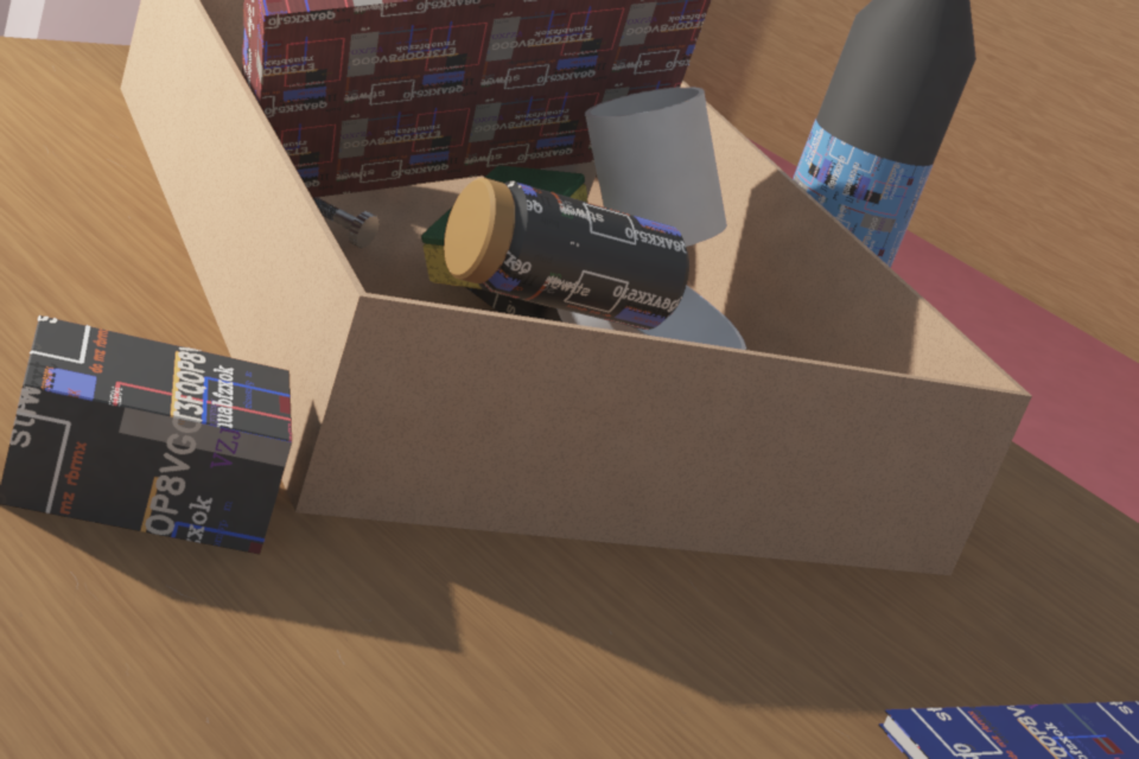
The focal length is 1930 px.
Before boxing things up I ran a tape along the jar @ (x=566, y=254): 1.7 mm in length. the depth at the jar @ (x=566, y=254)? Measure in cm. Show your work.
1.7 mm can't be right, so I'll go by the picture.
Real size ≈ 13.4 cm
Endpoints: (449, 222), (685, 286)
Apparent size = √((685 − 449)² + (286 − 222)²) = 245 px
Depth = focal length × real size ÷ apparent size = 1930 × 13.4 ÷ 245 = 105.6 cm
